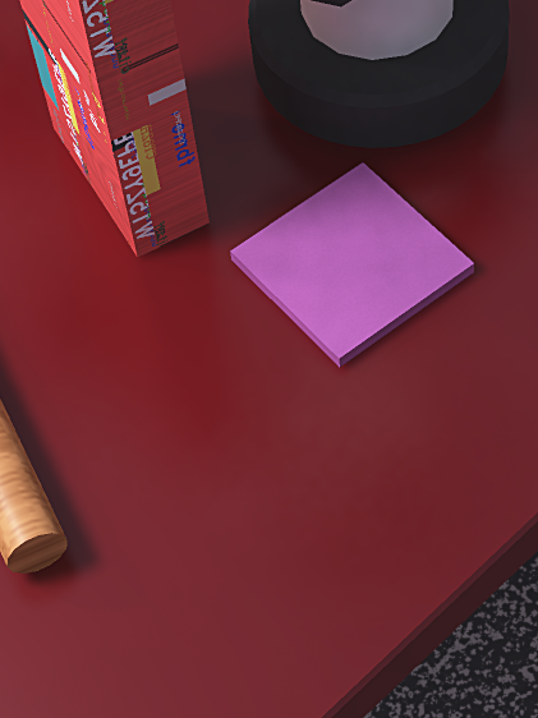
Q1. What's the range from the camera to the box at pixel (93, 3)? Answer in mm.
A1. 726

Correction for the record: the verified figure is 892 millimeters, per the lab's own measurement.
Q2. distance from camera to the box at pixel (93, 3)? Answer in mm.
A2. 892

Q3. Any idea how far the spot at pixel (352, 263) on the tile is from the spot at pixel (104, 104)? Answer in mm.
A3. 163

